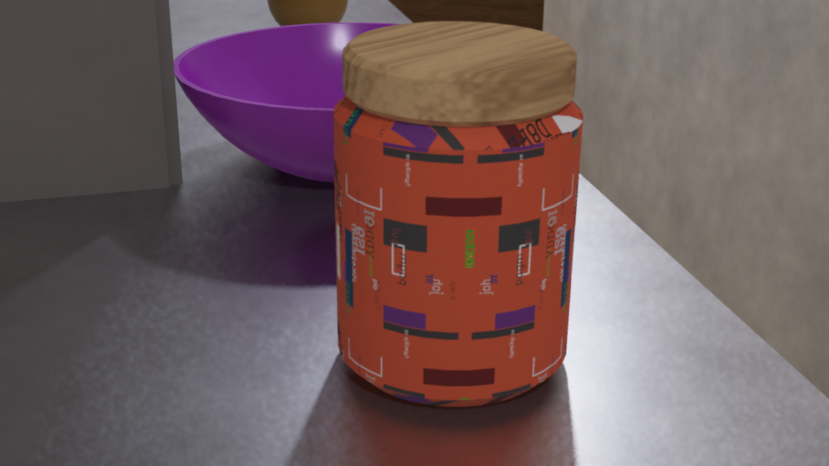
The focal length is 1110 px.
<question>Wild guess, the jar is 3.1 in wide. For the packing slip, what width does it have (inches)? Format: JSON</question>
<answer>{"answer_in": 2.8}</answer>
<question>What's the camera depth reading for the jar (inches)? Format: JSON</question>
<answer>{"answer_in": 12}</answer>
